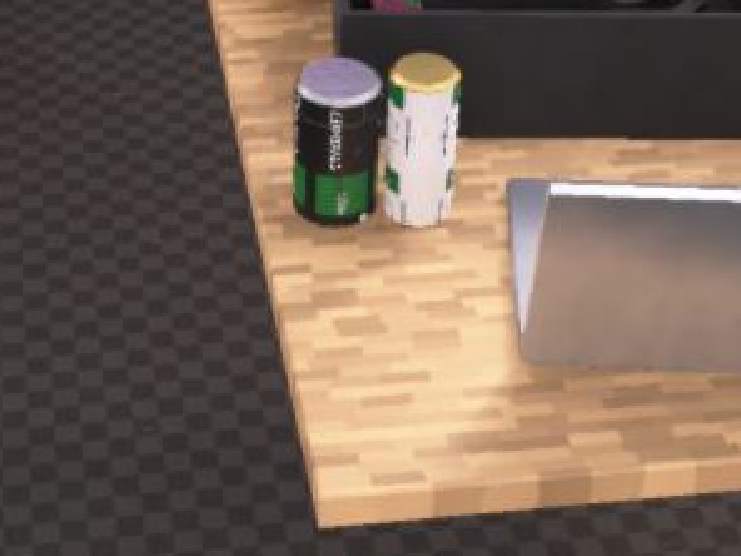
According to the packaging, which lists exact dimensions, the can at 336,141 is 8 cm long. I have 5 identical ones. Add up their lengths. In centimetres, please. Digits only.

40

